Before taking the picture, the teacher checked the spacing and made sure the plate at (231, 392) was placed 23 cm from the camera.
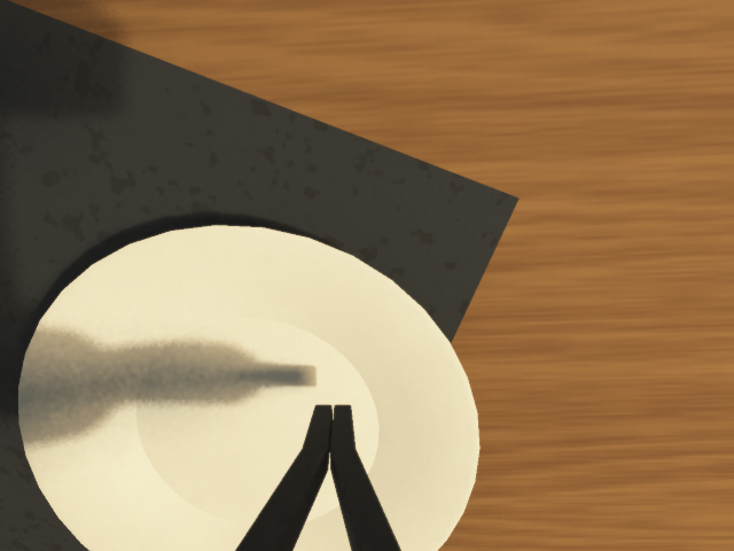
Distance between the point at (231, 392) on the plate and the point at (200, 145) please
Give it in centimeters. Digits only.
12
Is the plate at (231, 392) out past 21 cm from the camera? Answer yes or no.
yes
